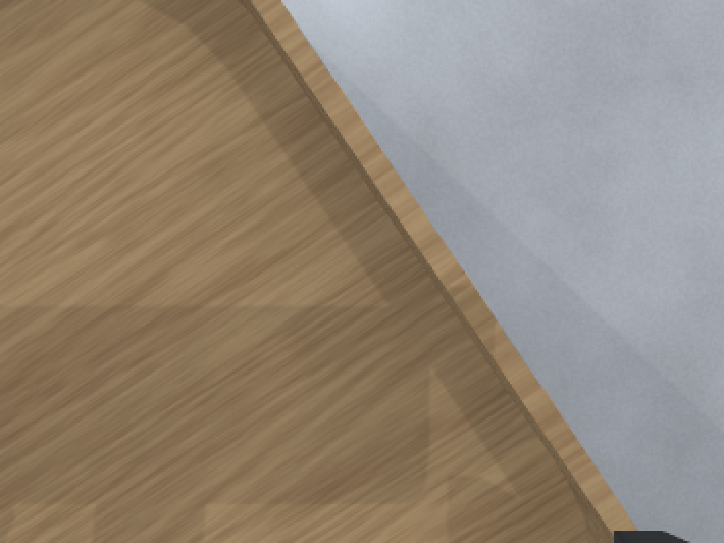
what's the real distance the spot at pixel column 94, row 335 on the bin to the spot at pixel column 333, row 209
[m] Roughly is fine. 0.06 meters or so.
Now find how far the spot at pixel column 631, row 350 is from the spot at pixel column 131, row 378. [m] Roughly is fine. Straight line: 0.11 meters.
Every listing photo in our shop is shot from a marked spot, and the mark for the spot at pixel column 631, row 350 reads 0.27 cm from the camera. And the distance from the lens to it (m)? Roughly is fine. It looks closer to 0.27 meters, so I'd double-check that 0.27 cm.
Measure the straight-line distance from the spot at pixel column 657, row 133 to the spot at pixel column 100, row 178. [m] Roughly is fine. About 0.12 meters, straight-line.
